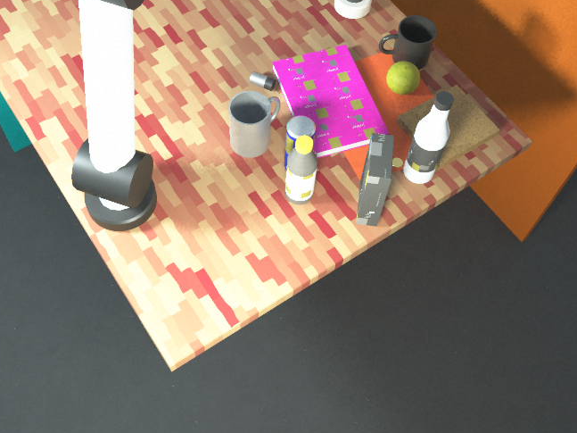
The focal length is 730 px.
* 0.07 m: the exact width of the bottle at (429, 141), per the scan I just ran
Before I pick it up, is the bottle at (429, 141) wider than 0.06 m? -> Yes
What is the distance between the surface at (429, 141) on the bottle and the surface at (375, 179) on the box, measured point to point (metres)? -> 0.18 m
